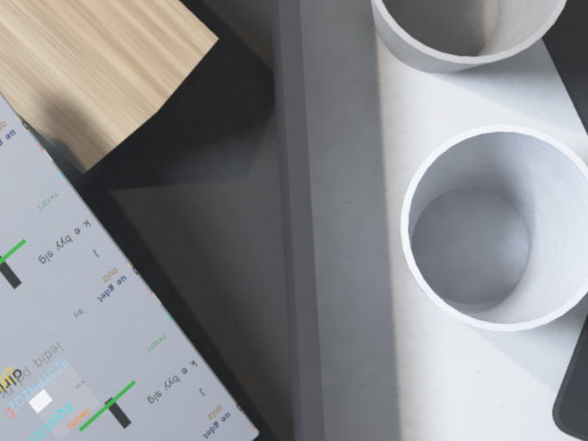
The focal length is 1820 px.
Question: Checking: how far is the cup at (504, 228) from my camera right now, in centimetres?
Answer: around 88 cm

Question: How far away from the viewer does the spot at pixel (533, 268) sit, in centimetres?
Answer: around 86.4 cm

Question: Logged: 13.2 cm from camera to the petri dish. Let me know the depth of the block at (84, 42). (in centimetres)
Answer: around 77.7 cm

